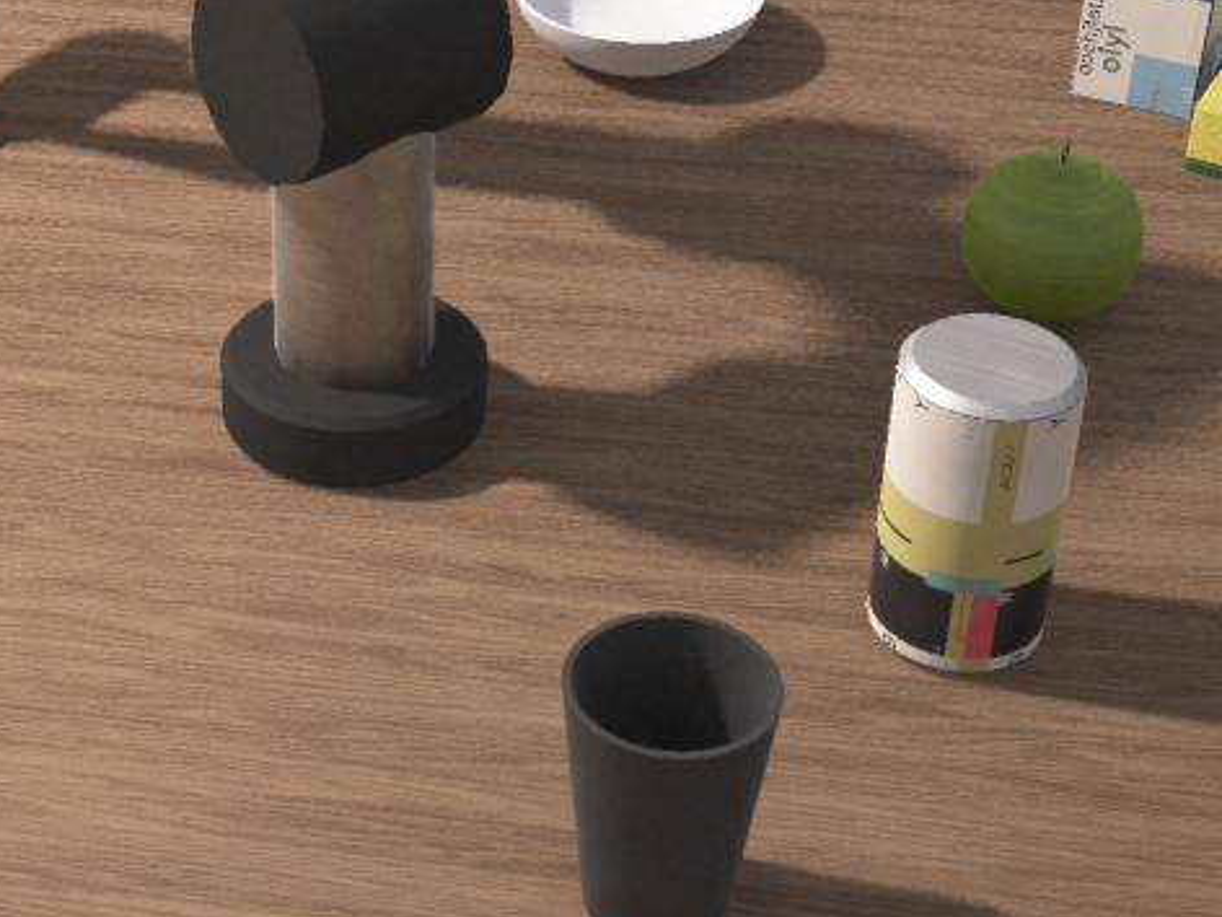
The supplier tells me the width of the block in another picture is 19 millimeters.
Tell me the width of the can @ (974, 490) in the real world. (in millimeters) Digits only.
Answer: 65
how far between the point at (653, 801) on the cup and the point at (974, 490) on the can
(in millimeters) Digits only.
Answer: 189
